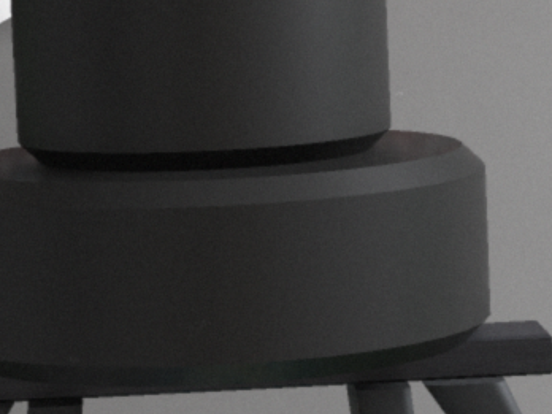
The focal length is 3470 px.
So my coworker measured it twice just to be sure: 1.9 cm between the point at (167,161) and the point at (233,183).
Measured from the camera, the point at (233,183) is 57.5 cm away.
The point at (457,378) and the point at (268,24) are 7.7 cm apart.
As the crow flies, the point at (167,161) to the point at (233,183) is 1.9 cm.
